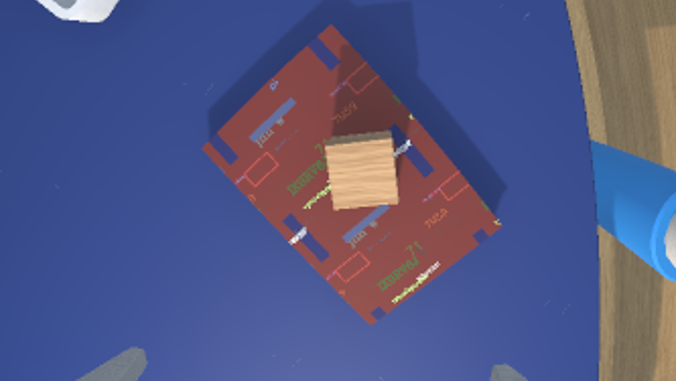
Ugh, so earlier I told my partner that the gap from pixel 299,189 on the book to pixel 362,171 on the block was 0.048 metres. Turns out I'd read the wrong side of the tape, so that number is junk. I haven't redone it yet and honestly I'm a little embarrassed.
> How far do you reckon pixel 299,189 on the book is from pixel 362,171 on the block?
It comes to 0.066 metres.
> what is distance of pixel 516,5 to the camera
Close to 0.304 metres.
